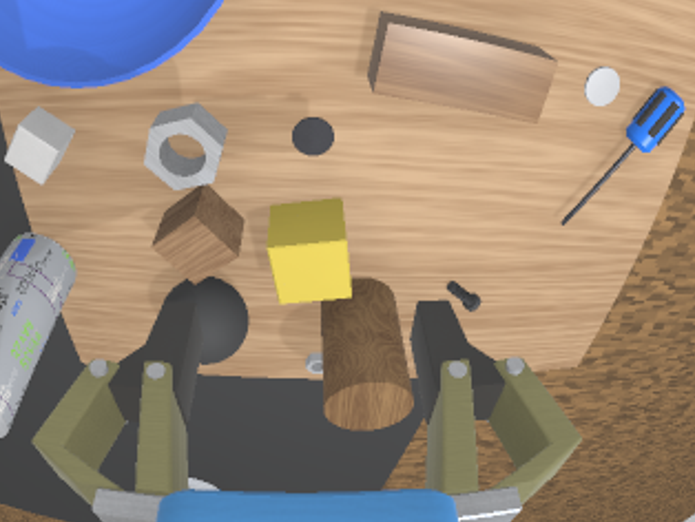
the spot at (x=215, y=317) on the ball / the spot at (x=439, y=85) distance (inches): 7
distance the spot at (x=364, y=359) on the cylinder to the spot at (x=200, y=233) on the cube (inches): 4.5
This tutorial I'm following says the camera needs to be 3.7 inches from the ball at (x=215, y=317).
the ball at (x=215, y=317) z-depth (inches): 11.2
